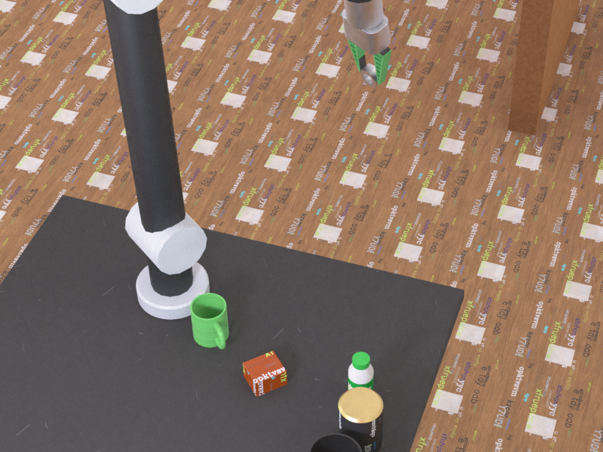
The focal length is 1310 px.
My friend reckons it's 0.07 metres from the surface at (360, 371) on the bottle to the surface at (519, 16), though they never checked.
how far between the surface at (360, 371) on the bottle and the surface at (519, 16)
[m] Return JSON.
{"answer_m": 2.65}
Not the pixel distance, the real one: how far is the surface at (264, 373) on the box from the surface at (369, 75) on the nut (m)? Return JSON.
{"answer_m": 0.59}
